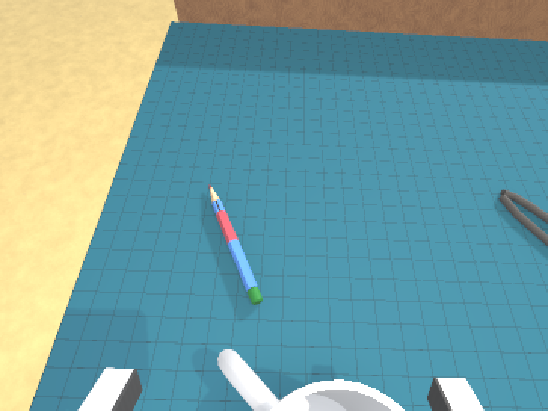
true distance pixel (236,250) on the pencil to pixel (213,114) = 16.4 centimeters
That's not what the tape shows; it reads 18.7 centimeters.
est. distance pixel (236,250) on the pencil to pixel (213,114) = 18.7 centimeters
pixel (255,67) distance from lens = 43.5 centimeters
